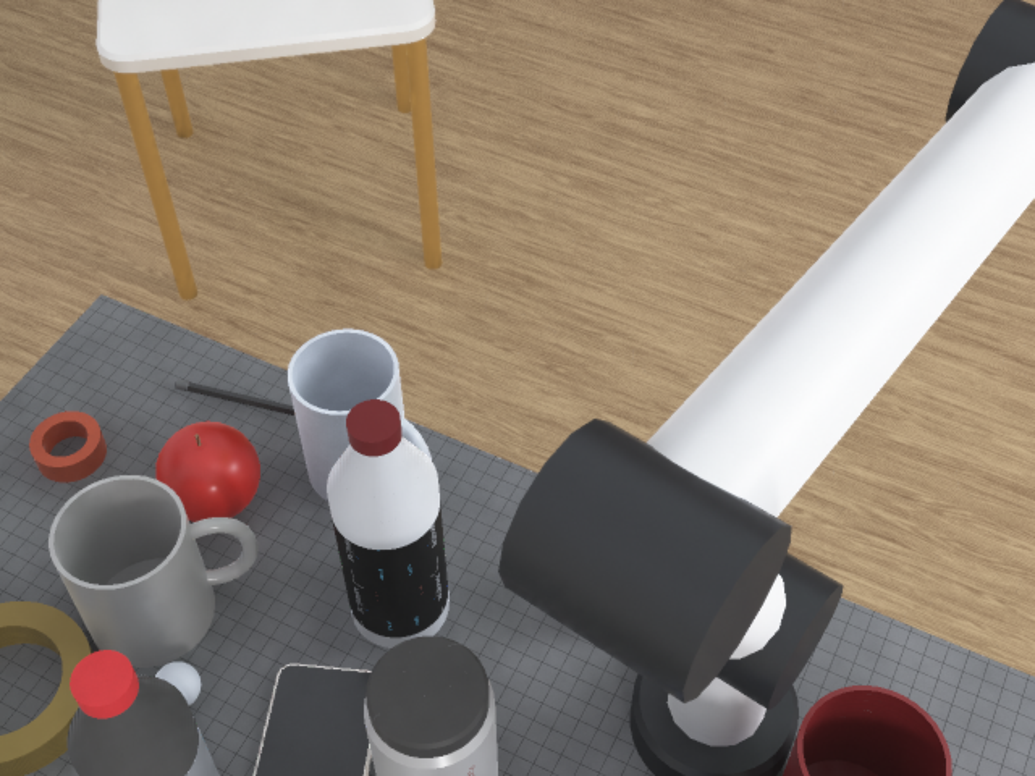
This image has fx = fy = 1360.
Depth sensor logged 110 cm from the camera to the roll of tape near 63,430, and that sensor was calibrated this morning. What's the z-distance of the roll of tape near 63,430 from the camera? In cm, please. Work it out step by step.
Depth ~ 110.0 cm (your figure)
There's nothing to calculate: the depth is 110.0 cm.
